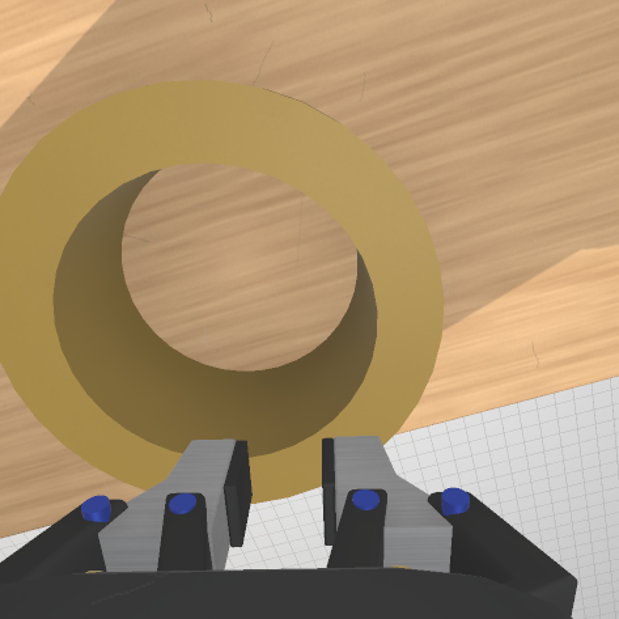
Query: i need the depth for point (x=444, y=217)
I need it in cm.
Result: 15.9
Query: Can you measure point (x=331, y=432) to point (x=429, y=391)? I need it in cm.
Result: 6.4
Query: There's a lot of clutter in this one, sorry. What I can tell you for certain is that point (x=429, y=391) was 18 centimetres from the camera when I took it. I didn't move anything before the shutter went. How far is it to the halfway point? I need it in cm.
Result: 9
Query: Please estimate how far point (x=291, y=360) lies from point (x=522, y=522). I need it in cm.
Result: 120.7
